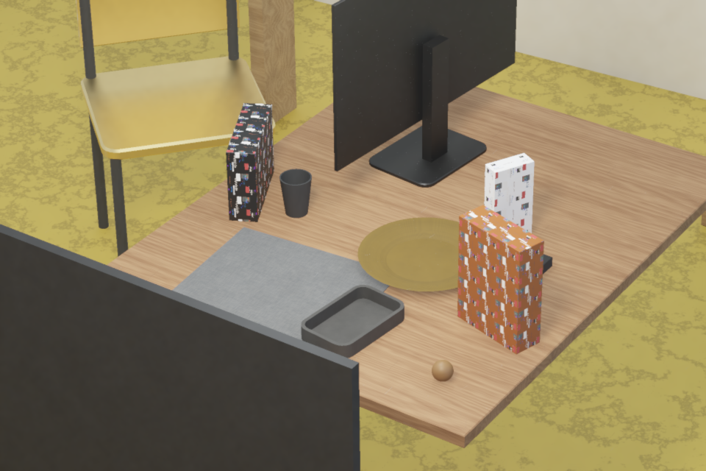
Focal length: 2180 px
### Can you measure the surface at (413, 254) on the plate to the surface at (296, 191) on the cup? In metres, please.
Somewhere around 0.28 m.

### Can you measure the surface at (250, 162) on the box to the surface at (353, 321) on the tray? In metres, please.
They're about 0.44 m apart.

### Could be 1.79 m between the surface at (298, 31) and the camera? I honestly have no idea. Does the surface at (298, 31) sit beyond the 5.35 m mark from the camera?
Yes.

